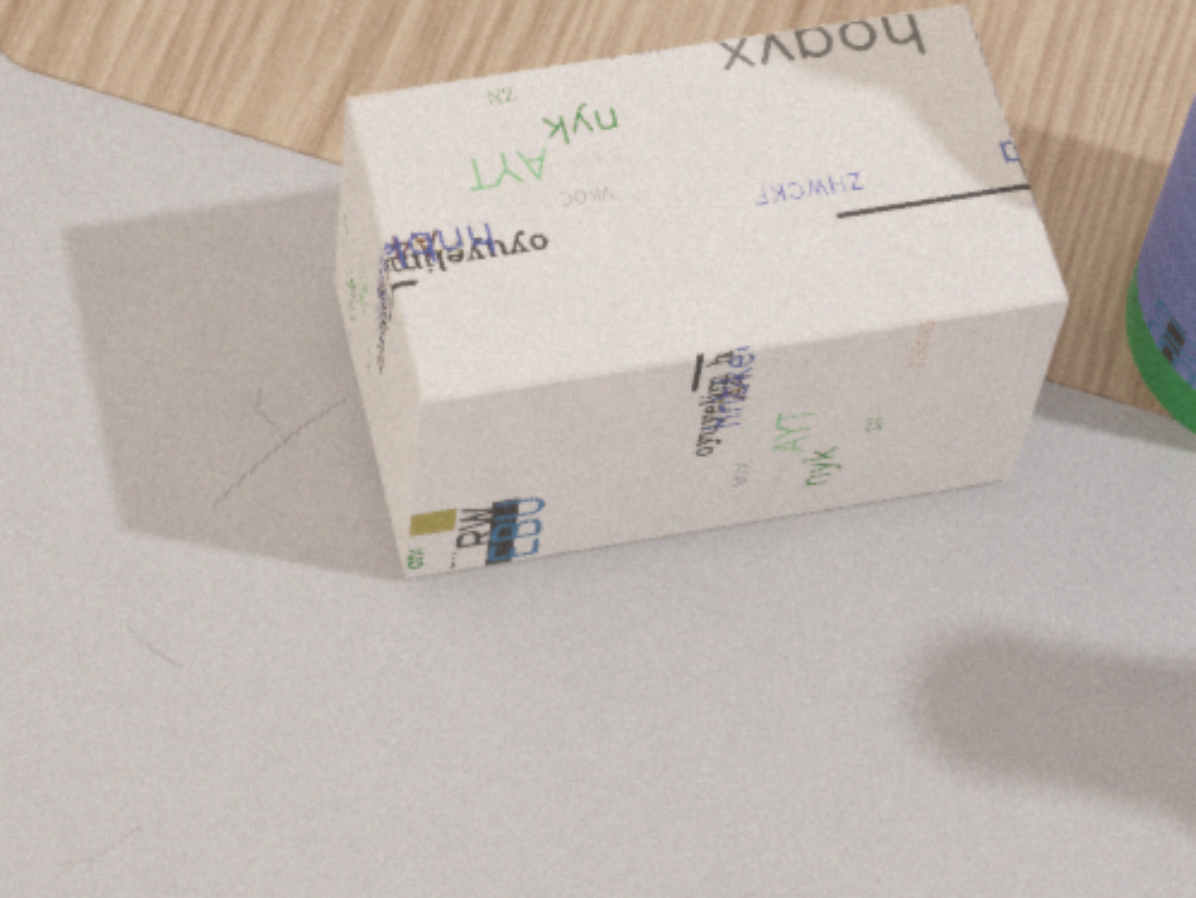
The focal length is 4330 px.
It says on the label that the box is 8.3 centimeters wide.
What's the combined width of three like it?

24.9 centimeters

